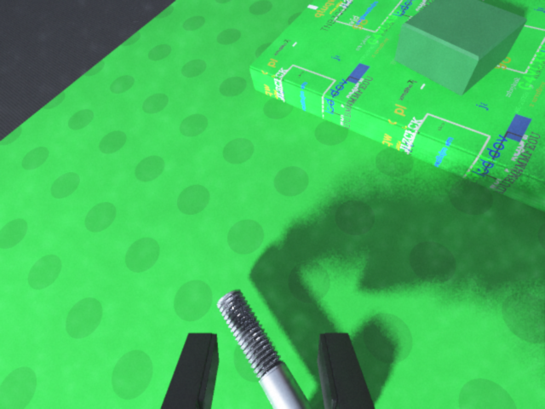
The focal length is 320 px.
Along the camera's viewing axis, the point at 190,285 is 15.3 cm out.
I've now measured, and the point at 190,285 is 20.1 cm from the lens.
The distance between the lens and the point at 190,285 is 20.1 cm.
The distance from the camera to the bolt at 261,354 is 15.3 cm.
